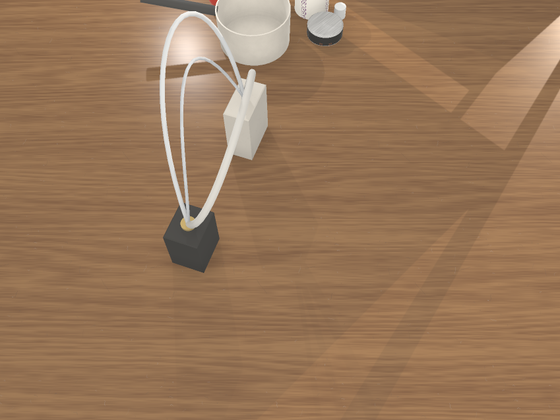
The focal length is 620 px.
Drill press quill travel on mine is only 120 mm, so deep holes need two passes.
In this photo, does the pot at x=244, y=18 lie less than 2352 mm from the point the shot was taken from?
yes
